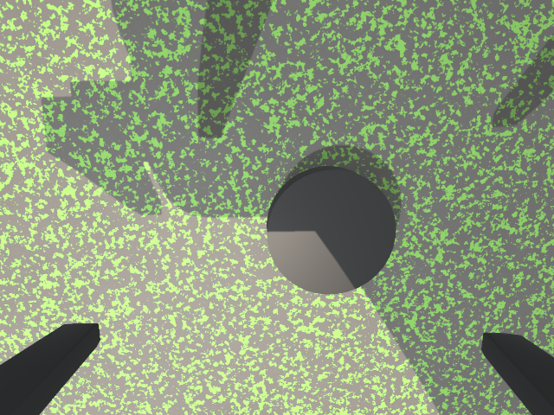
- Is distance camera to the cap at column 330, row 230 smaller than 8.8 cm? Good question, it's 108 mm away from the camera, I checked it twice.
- Nope
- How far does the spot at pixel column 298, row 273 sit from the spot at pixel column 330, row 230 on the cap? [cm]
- 1.5 cm
